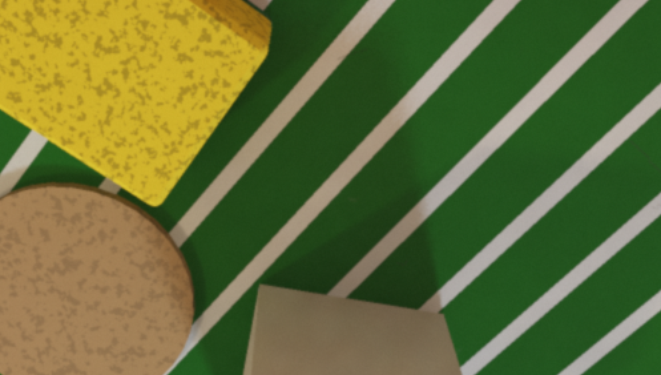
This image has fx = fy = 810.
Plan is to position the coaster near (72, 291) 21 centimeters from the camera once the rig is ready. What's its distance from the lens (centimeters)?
~27 centimeters.
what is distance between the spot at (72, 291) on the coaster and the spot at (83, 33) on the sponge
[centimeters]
~10 centimeters.
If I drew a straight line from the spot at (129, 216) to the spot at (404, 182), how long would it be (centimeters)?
~9 centimeters.
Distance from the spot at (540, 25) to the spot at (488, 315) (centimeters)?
~10 centimeters.
